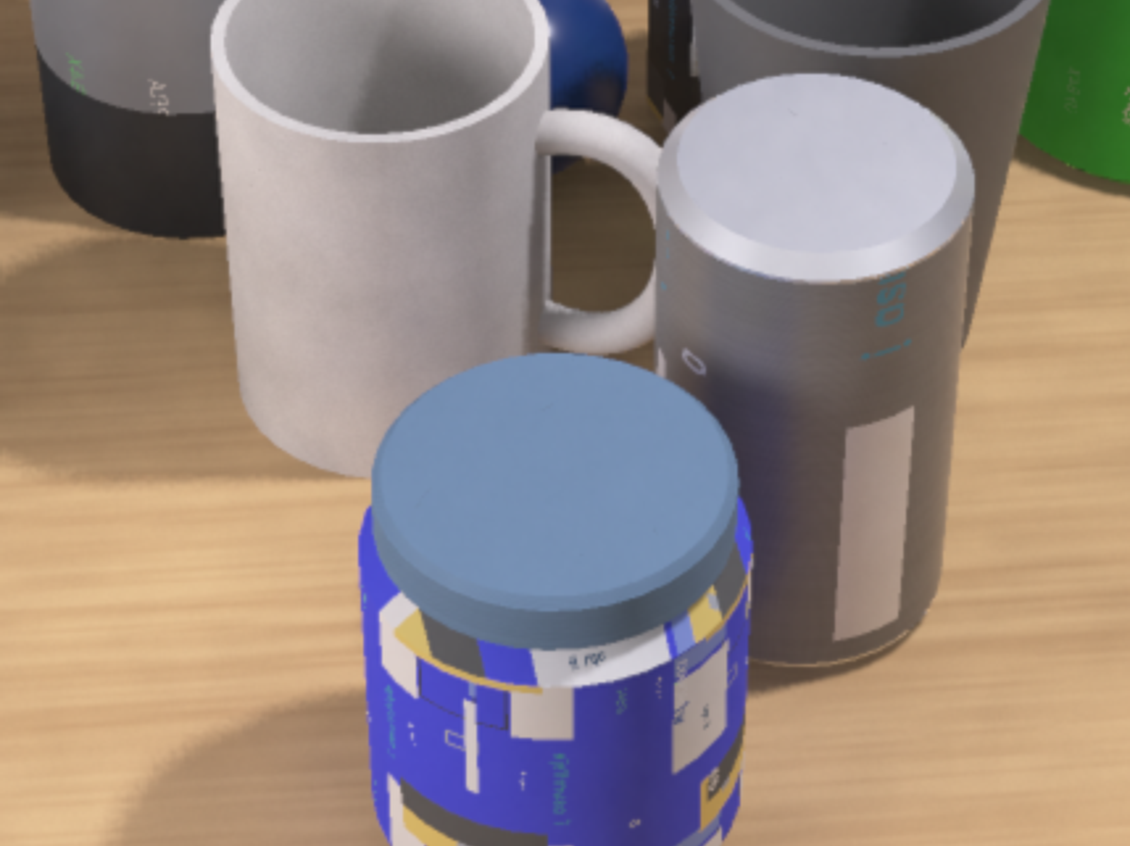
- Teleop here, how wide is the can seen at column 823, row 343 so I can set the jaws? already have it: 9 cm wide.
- 9 cm, as you mentioned.
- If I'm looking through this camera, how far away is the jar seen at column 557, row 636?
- 103 cm from the camera.
